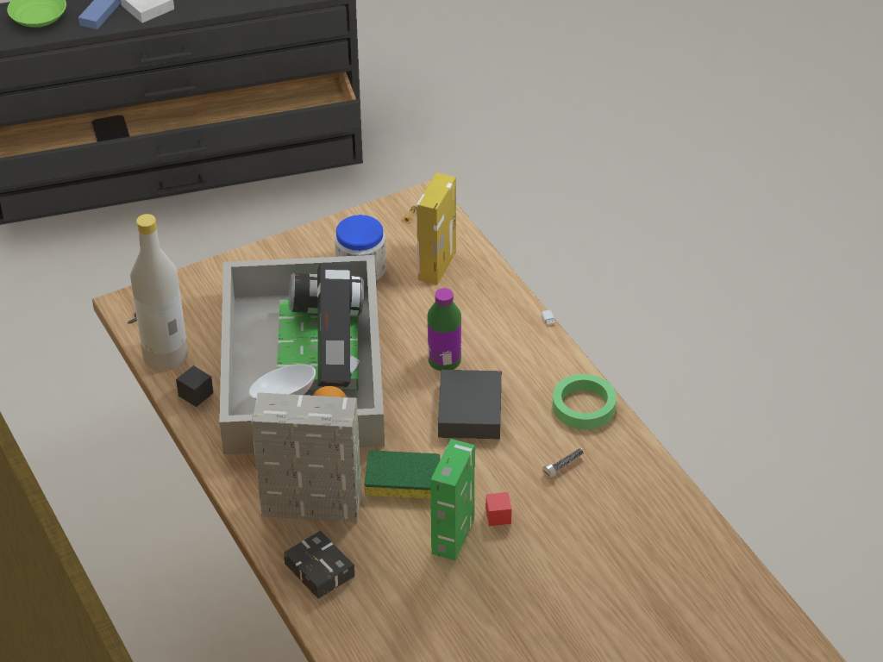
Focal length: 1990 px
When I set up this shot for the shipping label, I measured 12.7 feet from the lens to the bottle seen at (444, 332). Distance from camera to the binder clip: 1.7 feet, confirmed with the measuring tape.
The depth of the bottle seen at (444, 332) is 12.7 feet.
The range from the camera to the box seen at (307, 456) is 11.6 feet.
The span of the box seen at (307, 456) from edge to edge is 0.6 feet.
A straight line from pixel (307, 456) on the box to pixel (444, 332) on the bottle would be 1.5 feet long.
